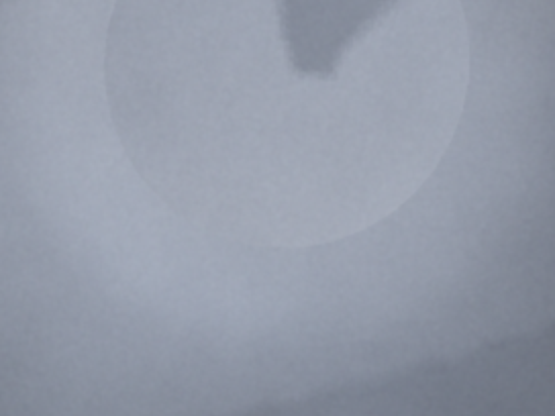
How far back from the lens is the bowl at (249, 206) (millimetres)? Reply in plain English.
The depth at the bowl at (249, 206) is 227 mm.
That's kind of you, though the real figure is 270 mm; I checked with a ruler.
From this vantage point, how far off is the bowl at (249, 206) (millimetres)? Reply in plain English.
The bowl at (249, 206) is at a depth of 270 mm.
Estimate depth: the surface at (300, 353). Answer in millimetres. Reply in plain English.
The camera sees the surface at (300, 353) at a depth of 265 mm.
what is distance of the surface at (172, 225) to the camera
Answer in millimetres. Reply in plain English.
The camera is separated from the surface at (172, 225) by 269 mm.
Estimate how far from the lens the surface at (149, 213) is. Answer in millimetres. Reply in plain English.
The range from the camera to the surface at (149, 213) is 268 mm.
